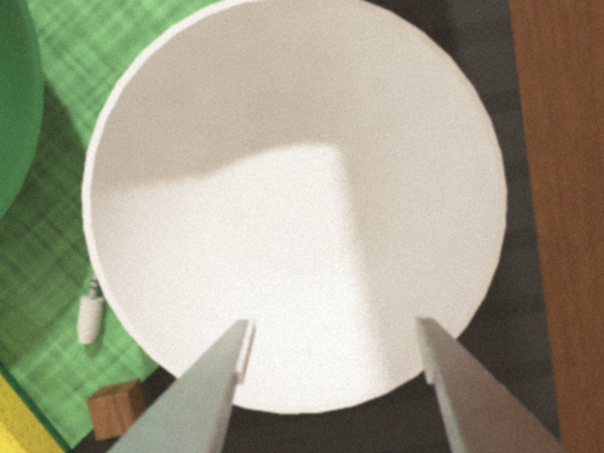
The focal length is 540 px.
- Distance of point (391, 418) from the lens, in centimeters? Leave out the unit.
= 28.8
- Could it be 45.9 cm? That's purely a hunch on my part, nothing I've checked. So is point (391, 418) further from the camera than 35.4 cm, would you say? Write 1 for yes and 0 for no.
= 0
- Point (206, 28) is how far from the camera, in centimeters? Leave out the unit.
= 22.7
